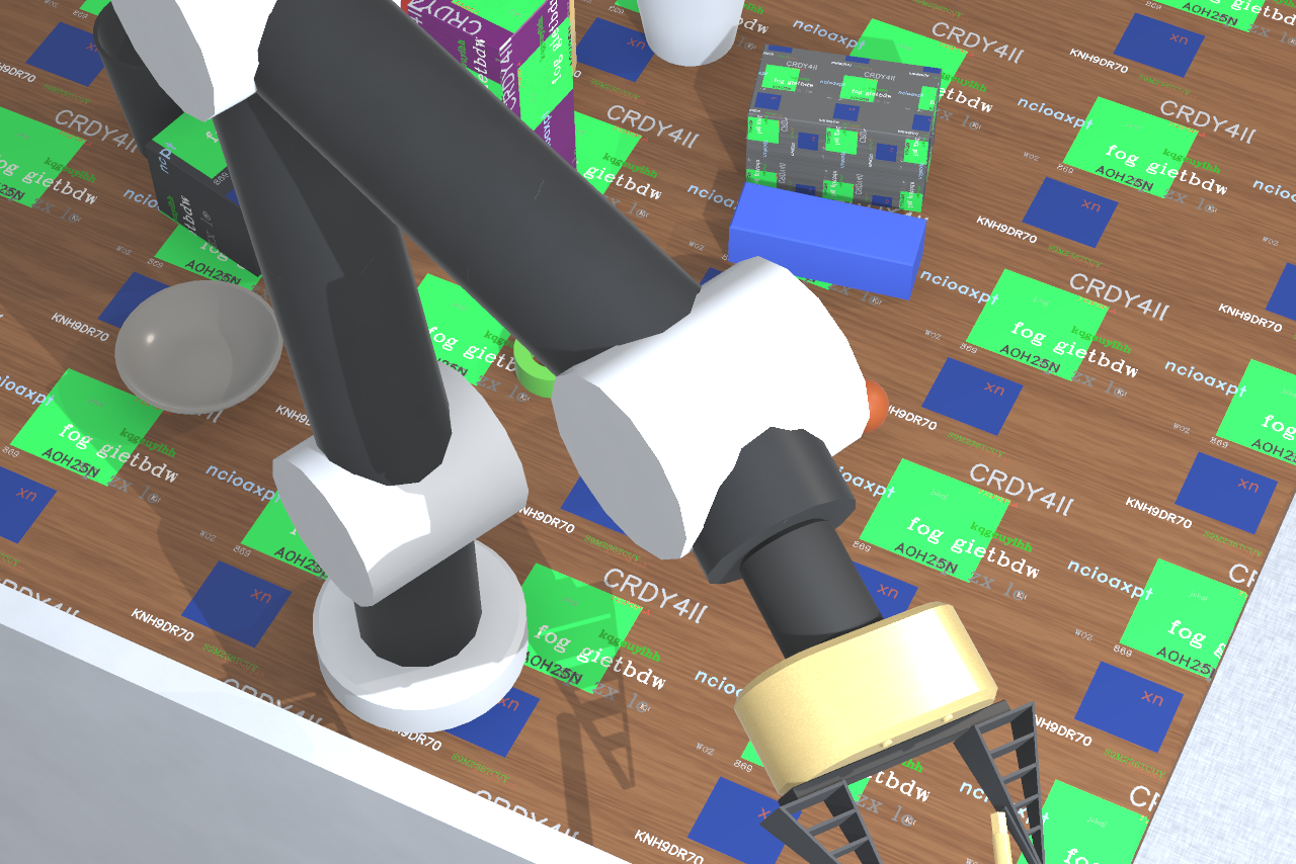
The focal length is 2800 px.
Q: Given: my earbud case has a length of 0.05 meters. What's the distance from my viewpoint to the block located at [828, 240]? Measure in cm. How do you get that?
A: Physical span: about 12.6 cm
Opposite edges: (732, 220), (921, 260)
Apparent span = sqrt((921 - 732)^2 + (260 - 220)^2) = 193 px
Distance from the camera = focal length * physical span / apparent span = 2800 * 12.6 / 193 = 182.8 cm
